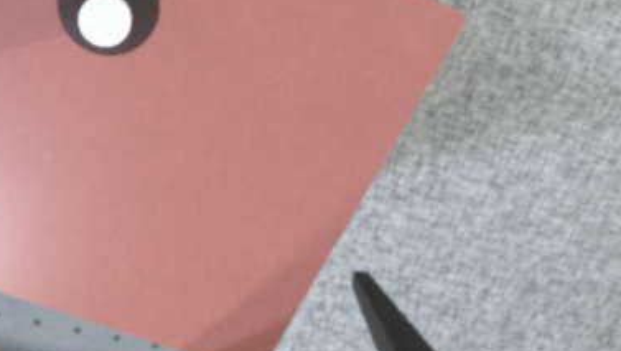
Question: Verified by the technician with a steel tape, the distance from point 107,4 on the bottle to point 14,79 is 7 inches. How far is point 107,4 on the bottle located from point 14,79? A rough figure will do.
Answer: 7 inches

